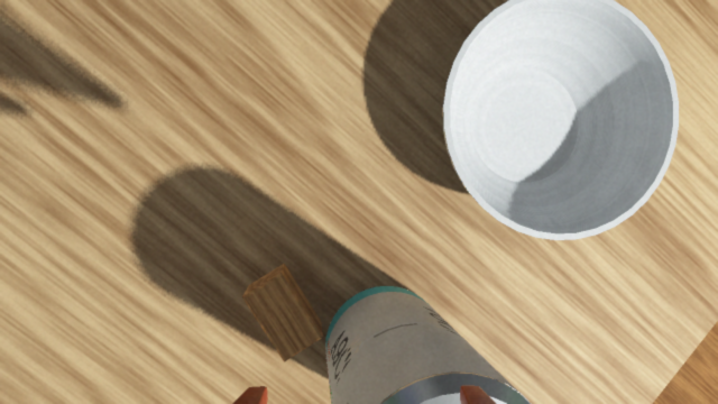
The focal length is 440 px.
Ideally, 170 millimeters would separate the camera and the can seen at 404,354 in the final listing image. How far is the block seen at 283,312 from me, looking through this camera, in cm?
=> 21.1
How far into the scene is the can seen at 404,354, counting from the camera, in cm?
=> 14.8
